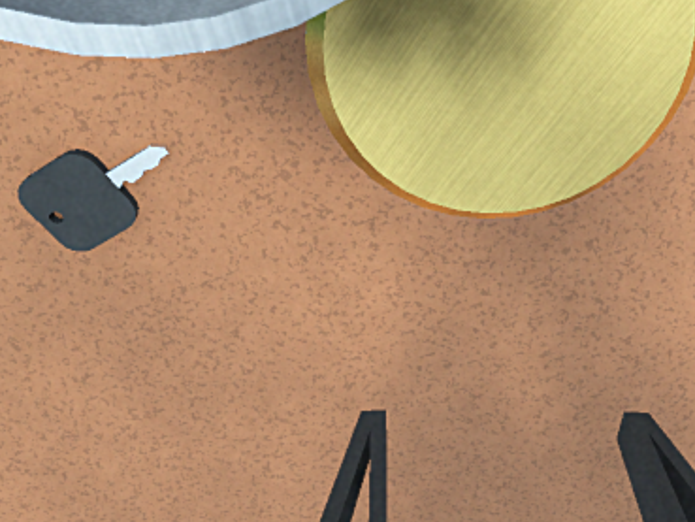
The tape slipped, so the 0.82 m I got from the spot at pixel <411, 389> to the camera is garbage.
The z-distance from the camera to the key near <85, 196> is 0.204 m.
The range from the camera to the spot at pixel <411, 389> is 0.248 m.
